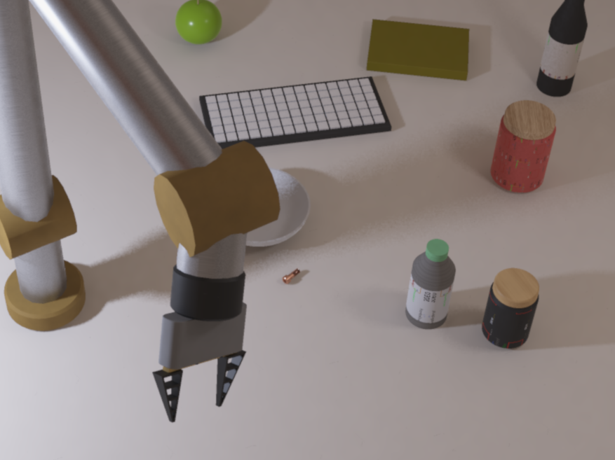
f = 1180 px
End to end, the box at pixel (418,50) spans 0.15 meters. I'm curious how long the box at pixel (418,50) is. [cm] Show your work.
Actual span = 15.0 cm (given)
No estimate is needed, so the answer is 15.0 cm.
